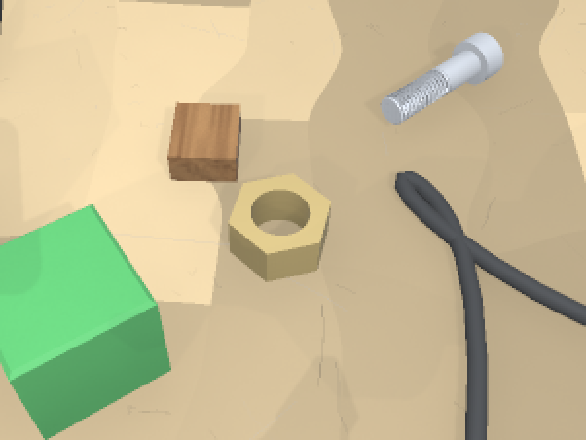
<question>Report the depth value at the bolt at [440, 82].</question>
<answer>24cm</answer>
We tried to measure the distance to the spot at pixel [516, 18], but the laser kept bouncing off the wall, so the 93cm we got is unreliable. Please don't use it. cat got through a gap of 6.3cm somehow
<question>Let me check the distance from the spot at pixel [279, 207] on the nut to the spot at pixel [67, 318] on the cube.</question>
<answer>7.7cm</answer>
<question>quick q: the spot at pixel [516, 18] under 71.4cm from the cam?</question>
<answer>yes</answer>
